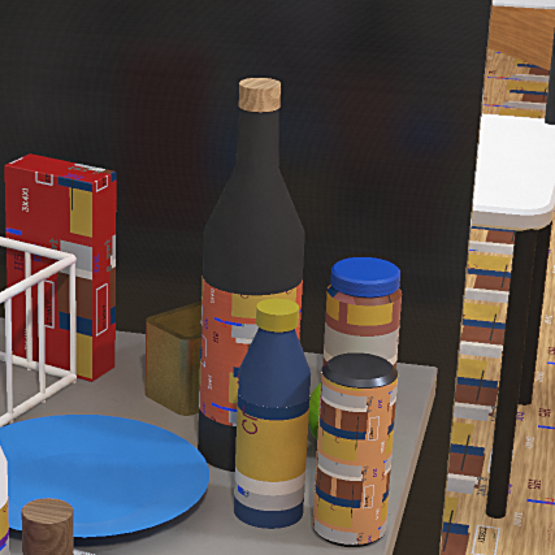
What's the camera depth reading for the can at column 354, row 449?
~1.27 metres.
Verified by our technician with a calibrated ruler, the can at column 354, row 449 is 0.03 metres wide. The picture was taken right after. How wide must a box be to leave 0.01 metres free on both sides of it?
0.05 metres.
